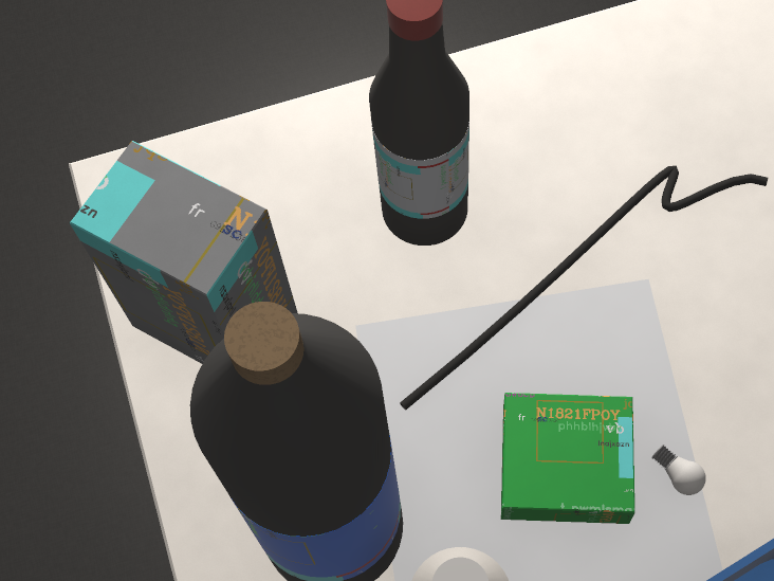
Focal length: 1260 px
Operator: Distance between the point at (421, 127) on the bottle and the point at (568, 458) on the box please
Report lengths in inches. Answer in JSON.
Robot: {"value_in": 8.7}
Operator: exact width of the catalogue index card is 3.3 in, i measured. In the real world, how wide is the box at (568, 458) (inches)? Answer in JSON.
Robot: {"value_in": 3.2}
